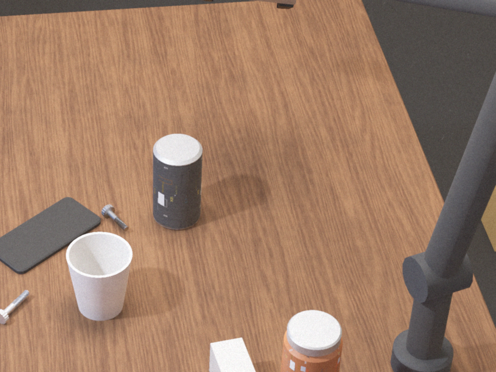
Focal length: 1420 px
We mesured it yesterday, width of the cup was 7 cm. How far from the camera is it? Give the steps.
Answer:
Physical span ≈ 7.0 cm (from the question)
Edge pixels: (69, 270), (127, 281)
Span in pixels = √((127 - 69)² + (281 - 270)²) = 59 px
Depth = focal length · physical span / span in pixels = 1420 · 7.0 / 59 = 168.5 cm
